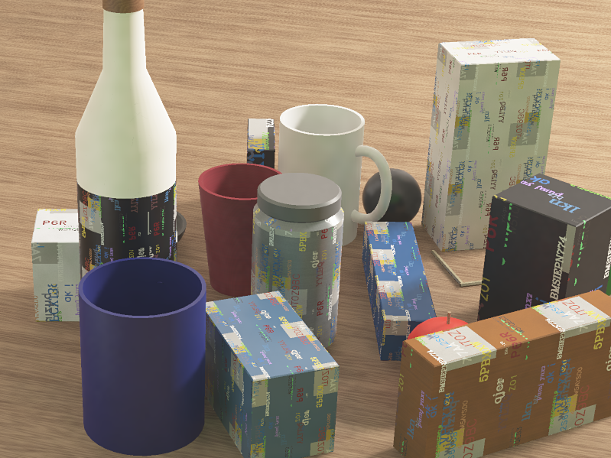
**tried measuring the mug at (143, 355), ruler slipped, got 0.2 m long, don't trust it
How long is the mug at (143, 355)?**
0.15 m.

